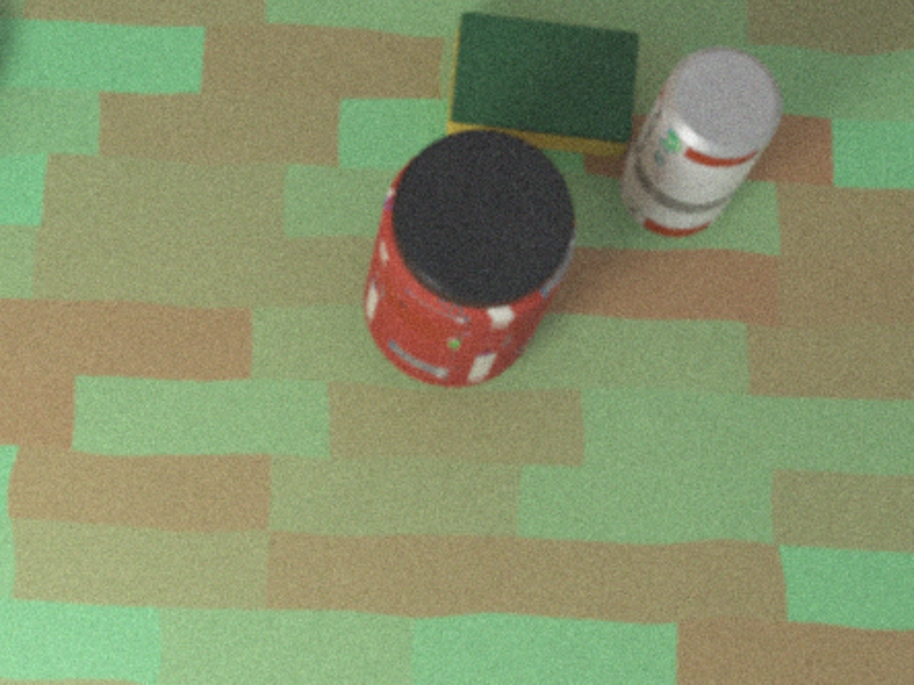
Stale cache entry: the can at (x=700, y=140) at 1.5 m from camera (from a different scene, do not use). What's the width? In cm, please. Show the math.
Distance ≈ 113.6 cm
Edge pixels: (648, 115), (749, 168)
Span in pixels = sqrt((749 - 648)^2 + (168 - 115)^2) = 114 px
Focal length ≈ 2500 px
True span = distance * span in pixels / focal length = 113.6 * 114 / 2500 = 5.2 cm
